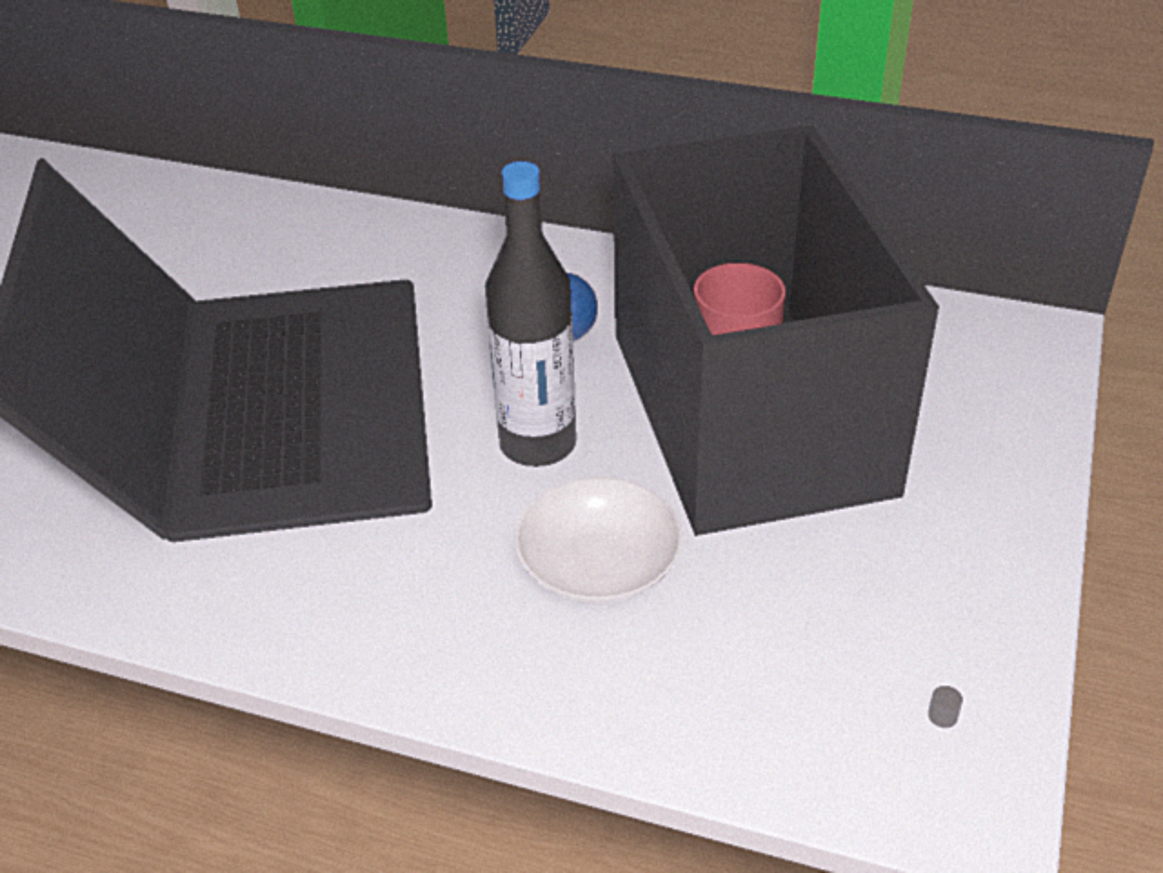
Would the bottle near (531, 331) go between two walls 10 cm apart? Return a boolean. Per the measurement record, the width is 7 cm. true
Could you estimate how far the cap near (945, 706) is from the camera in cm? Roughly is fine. That's 101 cm.
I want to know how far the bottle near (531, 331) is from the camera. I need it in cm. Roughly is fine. The depth is 114 cm.
